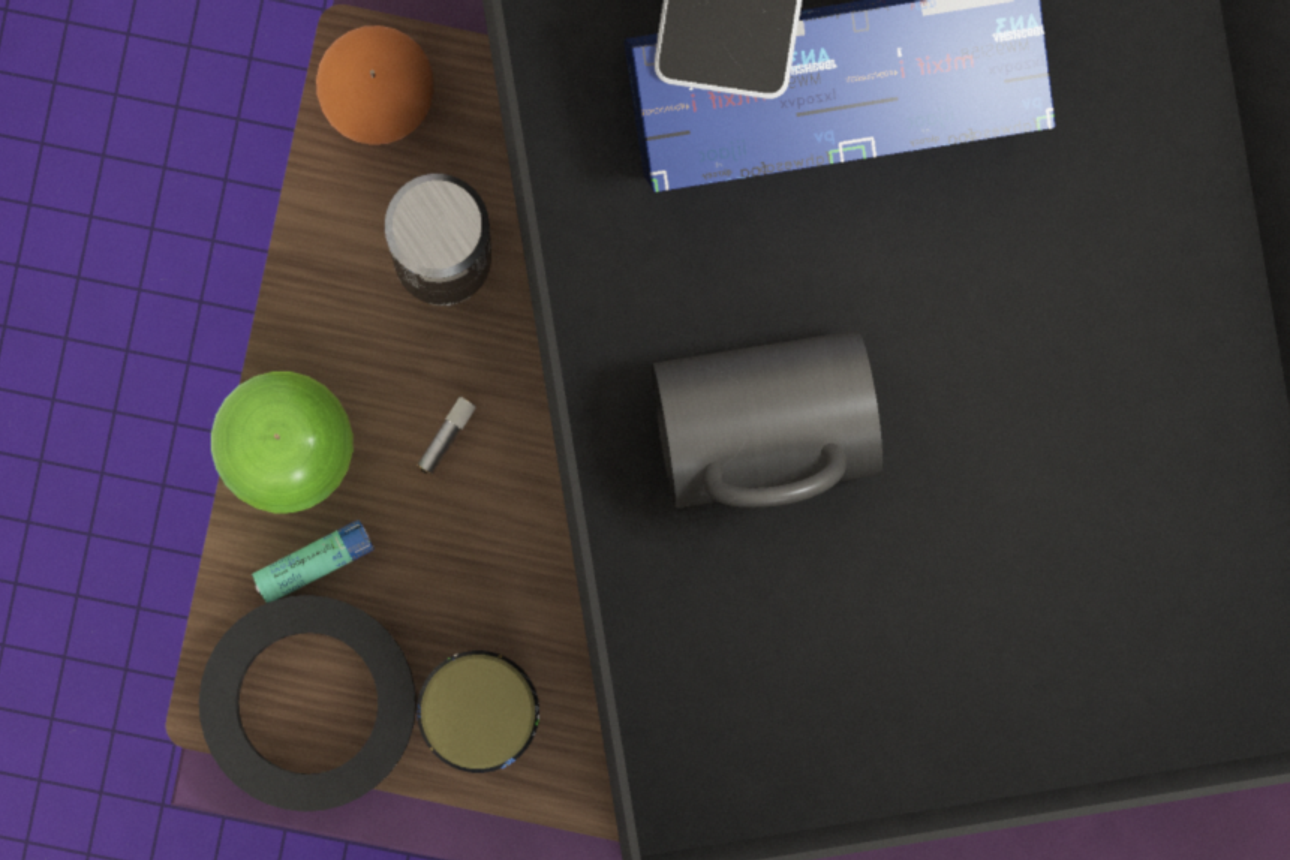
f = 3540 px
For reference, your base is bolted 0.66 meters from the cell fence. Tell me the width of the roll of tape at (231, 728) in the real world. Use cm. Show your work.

Distance ≈ 188.8 cm
Edges: (231, 779), (382, 627)
Size in pixels = √((382 − 231)² + (779 − 627)²) = 214 px
Real size = distance × size in pixels ÷ focal length = 188.8 × 214 ÷ 3540 = 11.4 cm
